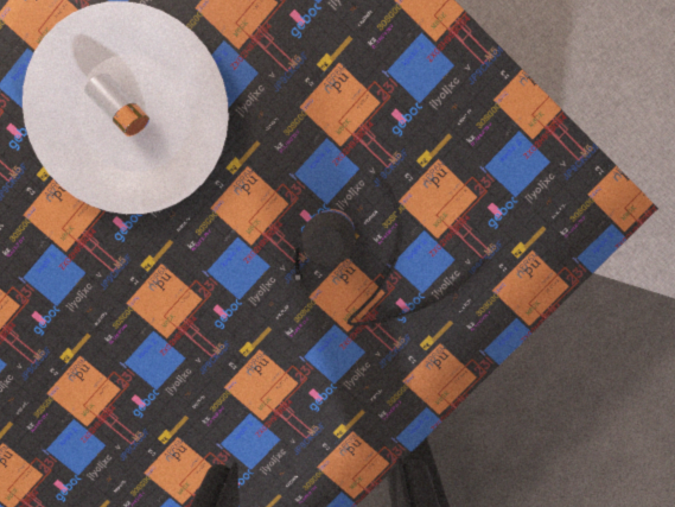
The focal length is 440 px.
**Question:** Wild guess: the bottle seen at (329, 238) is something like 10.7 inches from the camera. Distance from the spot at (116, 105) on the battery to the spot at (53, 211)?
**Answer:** 6.3 inches.

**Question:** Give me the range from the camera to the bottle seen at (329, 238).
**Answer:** 14.6 inches.

